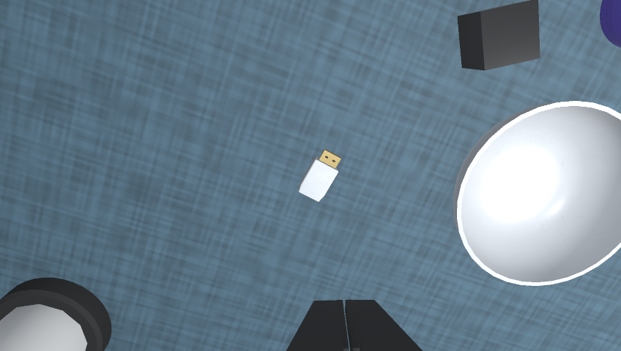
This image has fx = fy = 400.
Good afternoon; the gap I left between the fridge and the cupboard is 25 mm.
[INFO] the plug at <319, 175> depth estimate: 294 mm
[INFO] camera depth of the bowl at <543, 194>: 313 mm
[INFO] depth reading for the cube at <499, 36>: 245 mm
